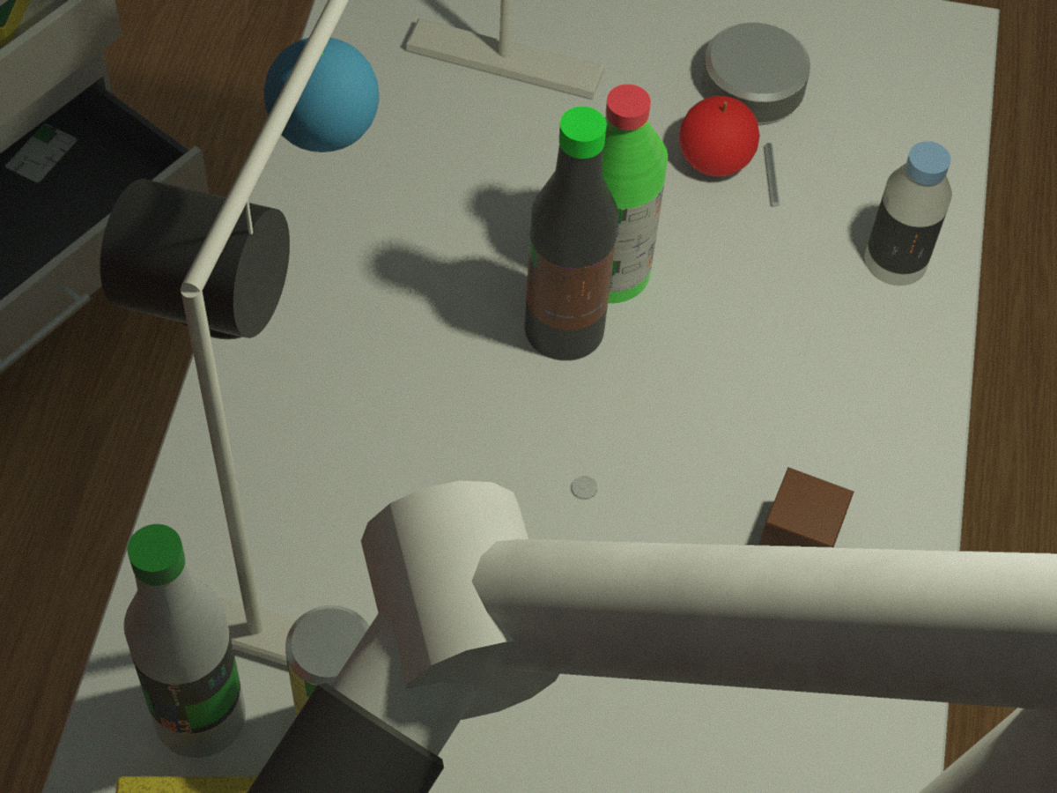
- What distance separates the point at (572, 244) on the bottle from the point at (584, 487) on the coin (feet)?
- 0.6 feet
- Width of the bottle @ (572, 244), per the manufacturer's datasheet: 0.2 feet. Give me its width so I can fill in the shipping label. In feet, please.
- 0.2 feet
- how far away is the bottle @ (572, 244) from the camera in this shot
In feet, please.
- 4.4 feet
